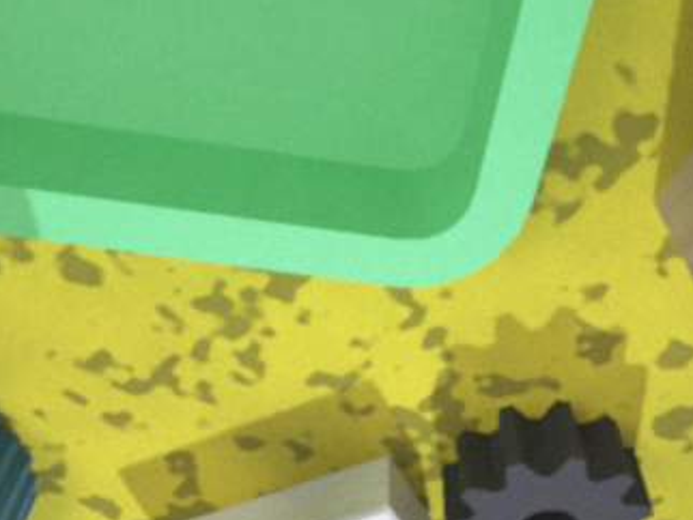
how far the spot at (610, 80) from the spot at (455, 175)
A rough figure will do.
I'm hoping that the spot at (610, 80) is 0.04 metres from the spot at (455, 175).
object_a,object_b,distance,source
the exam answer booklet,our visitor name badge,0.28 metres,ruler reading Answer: 0.03 metres
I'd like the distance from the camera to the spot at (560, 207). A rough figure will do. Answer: 0.14 metres
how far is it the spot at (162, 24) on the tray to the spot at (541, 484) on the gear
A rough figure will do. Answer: 0.1 metres
